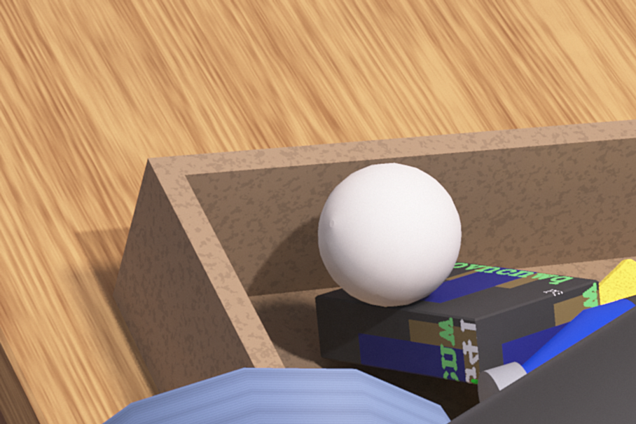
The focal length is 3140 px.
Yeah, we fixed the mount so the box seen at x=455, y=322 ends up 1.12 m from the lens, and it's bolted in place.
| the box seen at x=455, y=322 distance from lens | 1.12 m |
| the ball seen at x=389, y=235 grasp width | 0.05 m |
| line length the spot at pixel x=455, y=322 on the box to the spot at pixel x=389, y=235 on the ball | 0.04 m |
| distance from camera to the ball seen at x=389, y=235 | 1.11 m |
